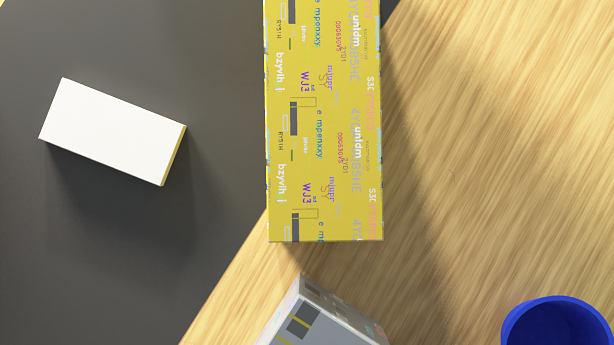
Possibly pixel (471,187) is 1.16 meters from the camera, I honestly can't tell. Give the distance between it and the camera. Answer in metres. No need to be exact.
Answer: 1.31
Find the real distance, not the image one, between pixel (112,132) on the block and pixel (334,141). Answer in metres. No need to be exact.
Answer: 0.22
